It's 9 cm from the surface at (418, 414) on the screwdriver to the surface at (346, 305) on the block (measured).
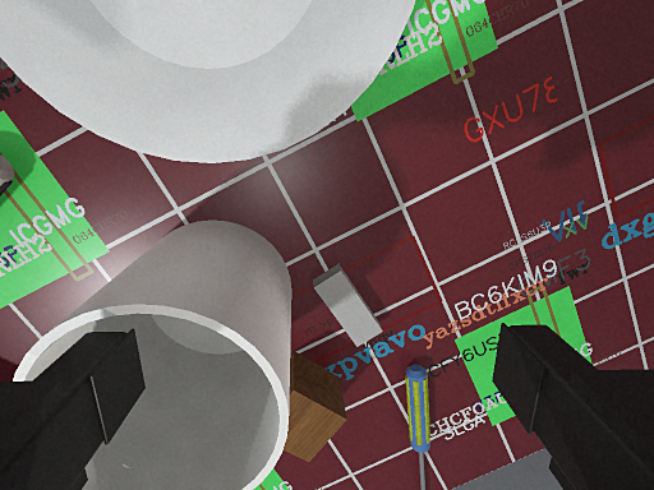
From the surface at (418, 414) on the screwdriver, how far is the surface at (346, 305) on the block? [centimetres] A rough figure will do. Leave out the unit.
9
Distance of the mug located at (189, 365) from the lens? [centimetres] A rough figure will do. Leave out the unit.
20
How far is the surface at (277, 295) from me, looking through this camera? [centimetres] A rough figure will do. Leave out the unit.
16
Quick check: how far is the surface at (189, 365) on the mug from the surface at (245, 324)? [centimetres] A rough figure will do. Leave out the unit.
11
